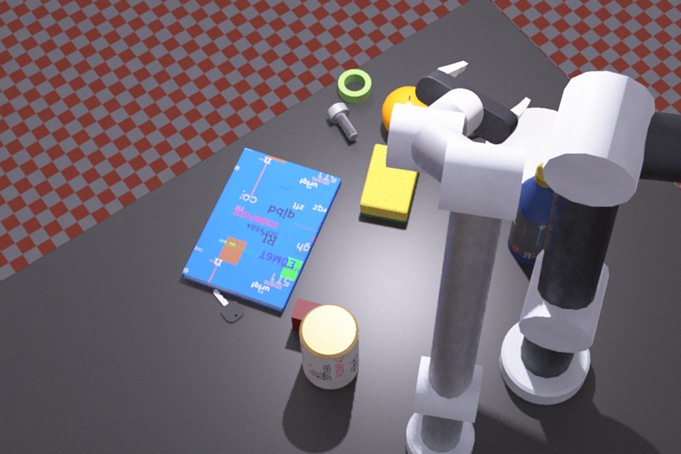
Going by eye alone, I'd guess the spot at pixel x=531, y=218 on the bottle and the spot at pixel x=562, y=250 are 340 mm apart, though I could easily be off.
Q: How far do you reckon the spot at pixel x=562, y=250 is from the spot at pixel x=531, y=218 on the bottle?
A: 302 mm
